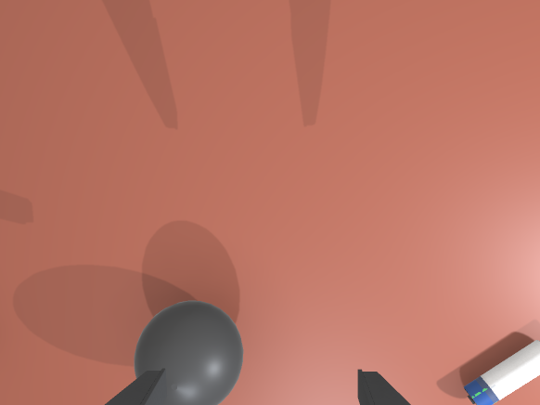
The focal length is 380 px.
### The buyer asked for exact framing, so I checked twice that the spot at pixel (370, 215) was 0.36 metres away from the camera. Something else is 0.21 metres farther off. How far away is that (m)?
It works out to 0.57 metres.

